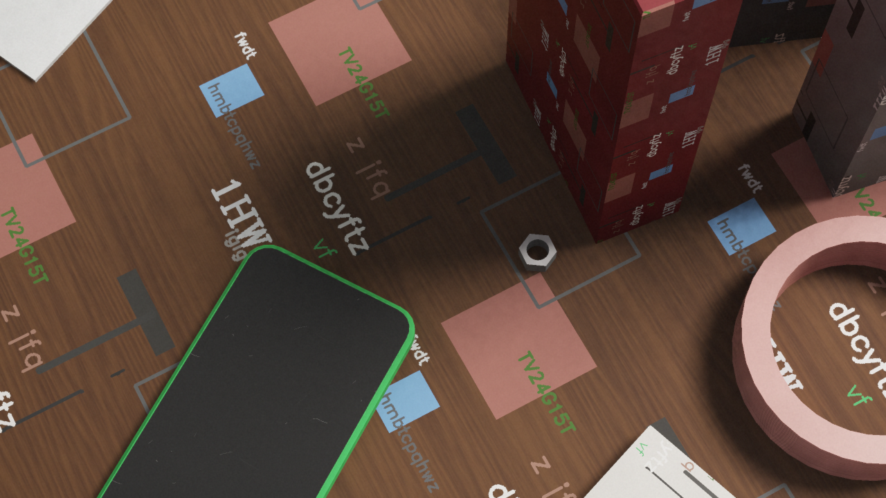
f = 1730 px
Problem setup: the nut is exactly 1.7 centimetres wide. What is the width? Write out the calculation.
Physical span = 1.7 cm (given)
There's nothing to calculate: the width is 1.7 cm.
